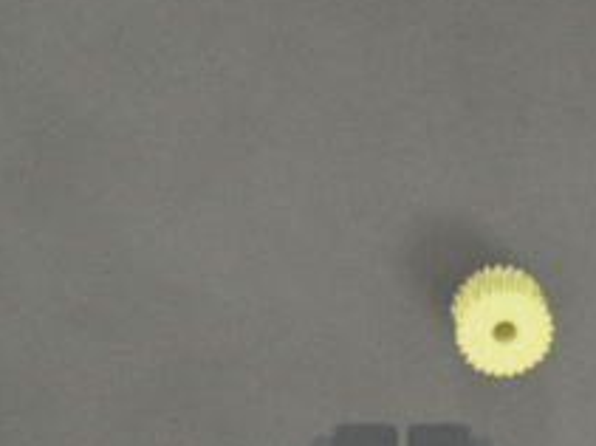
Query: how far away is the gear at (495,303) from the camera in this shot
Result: It's roughly 10.8 inches from the lens.
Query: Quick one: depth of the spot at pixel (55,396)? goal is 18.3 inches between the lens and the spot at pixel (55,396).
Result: The camera is 12 inches from the spot at pixel (55,396).
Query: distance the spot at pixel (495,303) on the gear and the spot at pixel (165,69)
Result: About 3.6 inches.
